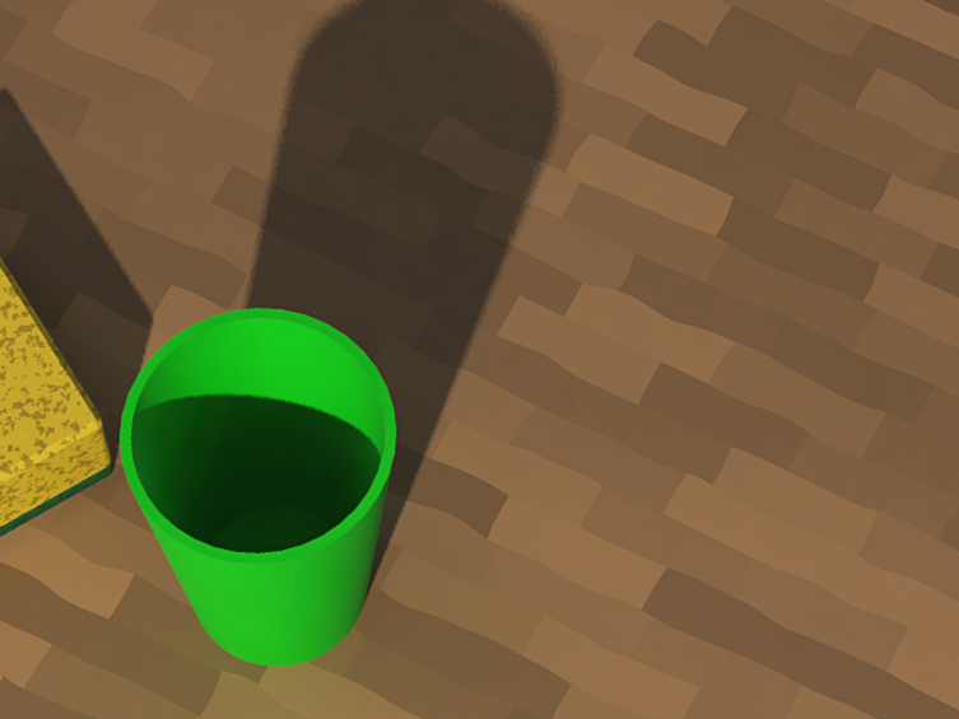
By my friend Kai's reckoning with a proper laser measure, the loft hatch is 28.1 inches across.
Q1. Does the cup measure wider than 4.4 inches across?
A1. No.

